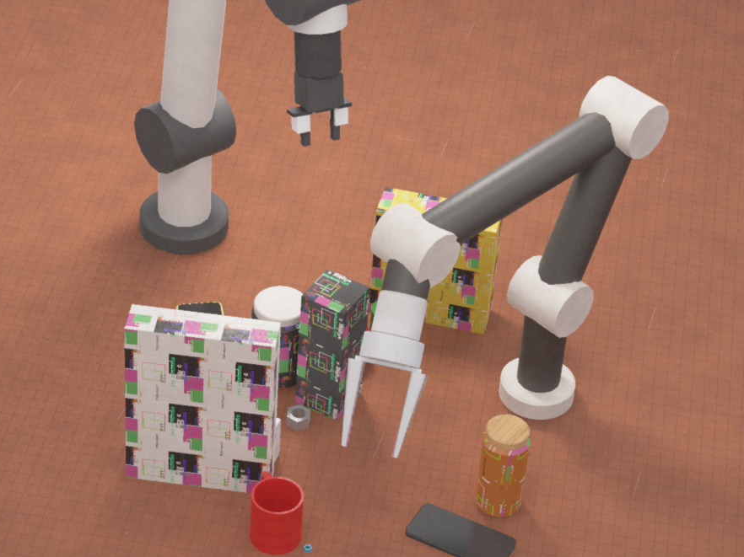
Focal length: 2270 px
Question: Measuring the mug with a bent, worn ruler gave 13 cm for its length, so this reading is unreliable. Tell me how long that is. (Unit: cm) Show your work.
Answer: Depth: about 306.2 cm
Edge pixels: (274, 554), (278, 477)
Size in the image = sqrt((278 - 274)^2 + (554 - 477)^2) = 77 px
Real size = depth * size in the image / focal length = 306.2 * 77 / 2270 = 10.4 cm
